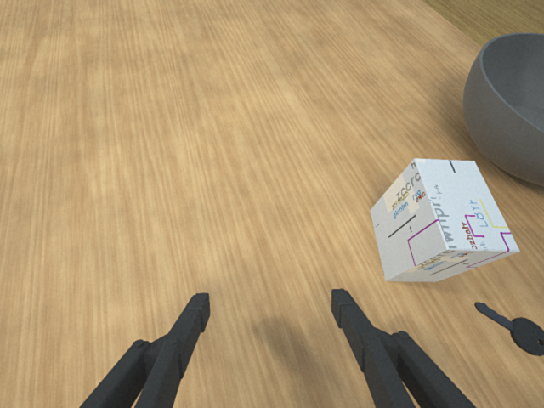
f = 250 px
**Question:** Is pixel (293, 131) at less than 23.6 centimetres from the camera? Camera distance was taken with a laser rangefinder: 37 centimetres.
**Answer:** no

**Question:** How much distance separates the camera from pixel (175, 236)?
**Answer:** about 27.8 centimetres

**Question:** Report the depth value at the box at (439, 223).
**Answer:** about 19.4 centimetres

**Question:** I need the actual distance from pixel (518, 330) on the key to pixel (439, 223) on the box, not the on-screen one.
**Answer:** about 17 centimetres

